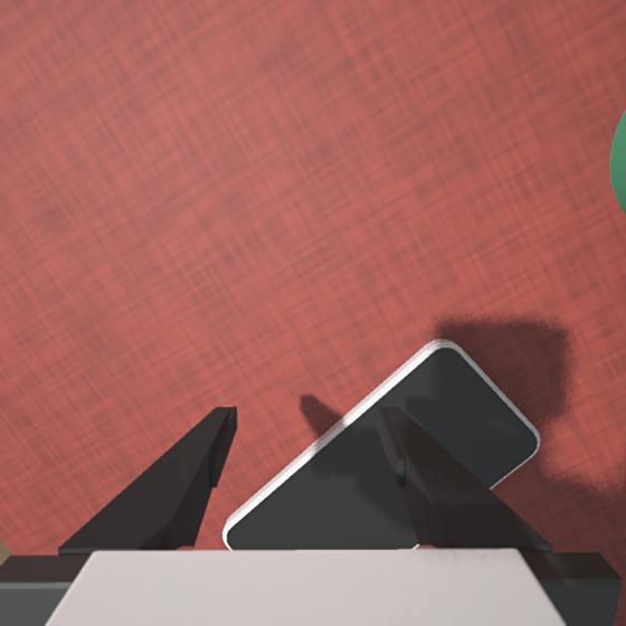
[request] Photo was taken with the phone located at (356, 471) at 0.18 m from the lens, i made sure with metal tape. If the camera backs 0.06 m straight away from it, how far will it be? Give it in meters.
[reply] 0.24 m.
